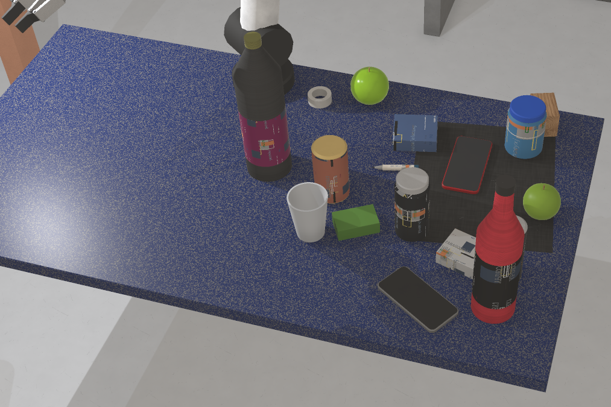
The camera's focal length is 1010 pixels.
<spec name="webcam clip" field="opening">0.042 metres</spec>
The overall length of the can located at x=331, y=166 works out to 0.13 metres.
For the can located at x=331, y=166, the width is 0.06 metres.
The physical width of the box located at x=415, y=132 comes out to 0.09 metres.
